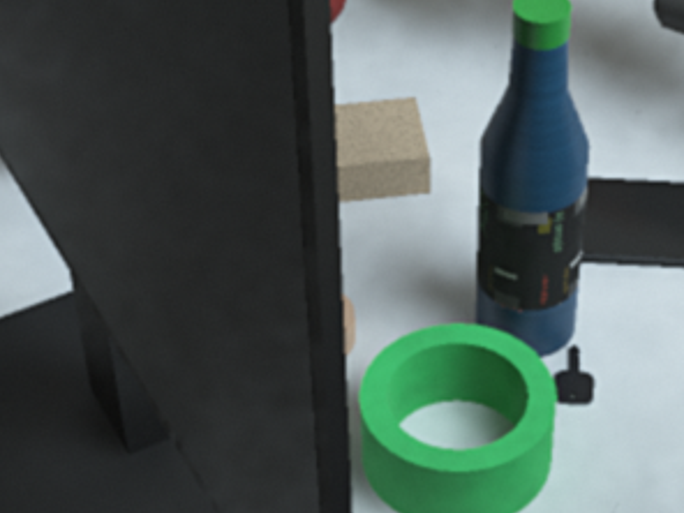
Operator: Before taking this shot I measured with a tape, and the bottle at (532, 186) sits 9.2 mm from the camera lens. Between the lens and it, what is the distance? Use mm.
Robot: Roughly 953 mm. The 9.2 mm figure must have the wrong number or unit.
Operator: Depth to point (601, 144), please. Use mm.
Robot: about 1183 mm
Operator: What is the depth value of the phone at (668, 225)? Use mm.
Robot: about 1112 mm
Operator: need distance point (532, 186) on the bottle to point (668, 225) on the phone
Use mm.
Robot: about 190 mm
